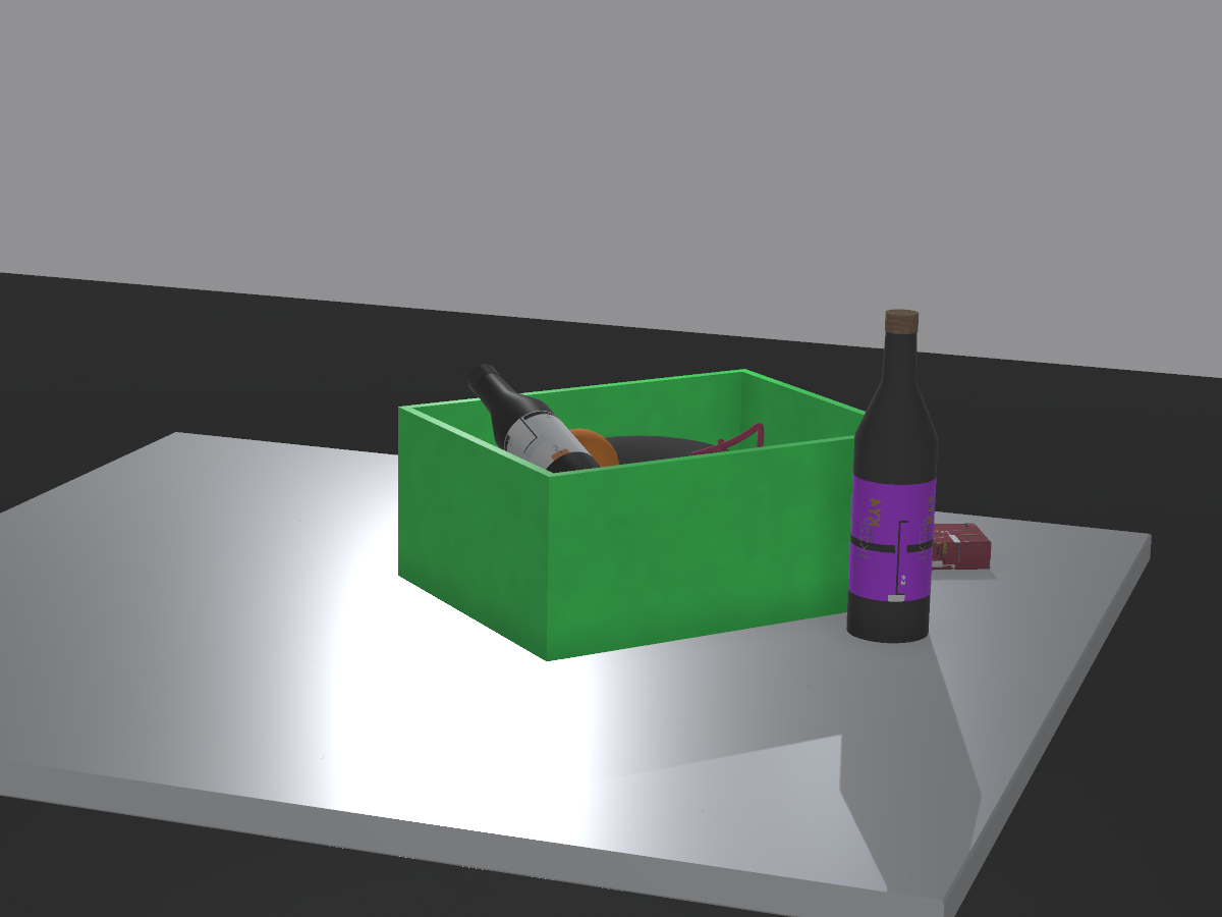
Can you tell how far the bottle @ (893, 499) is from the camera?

2.48 metres.

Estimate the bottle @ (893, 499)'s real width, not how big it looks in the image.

0.07 metres.

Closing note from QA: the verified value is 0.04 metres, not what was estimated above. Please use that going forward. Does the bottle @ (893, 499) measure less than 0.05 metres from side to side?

Yes.

